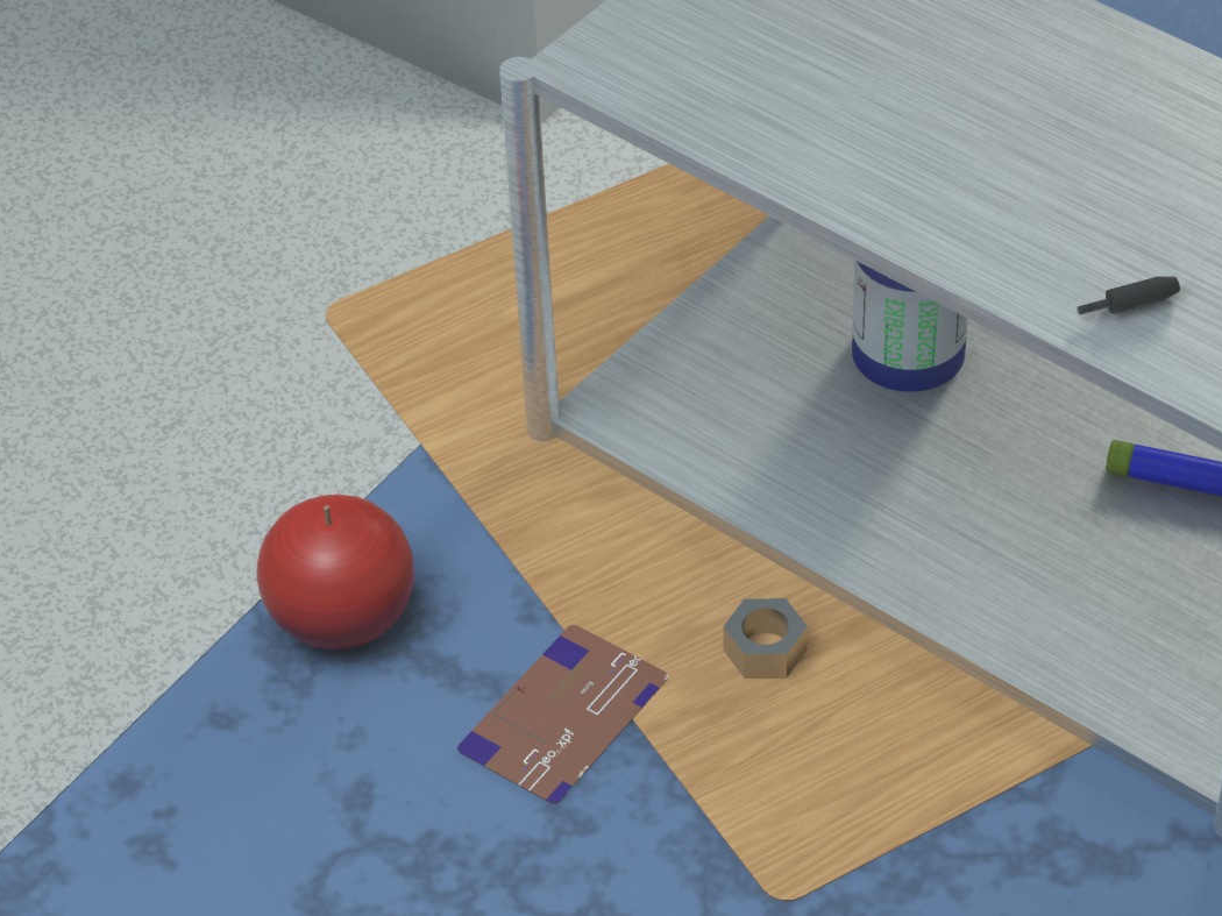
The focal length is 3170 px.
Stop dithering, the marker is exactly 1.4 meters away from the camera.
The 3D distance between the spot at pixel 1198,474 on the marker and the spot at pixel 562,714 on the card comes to 0.3 meters.
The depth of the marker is 1.4 meters.
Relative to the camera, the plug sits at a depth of 1.19 meters.
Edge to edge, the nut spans 0.03 meters.
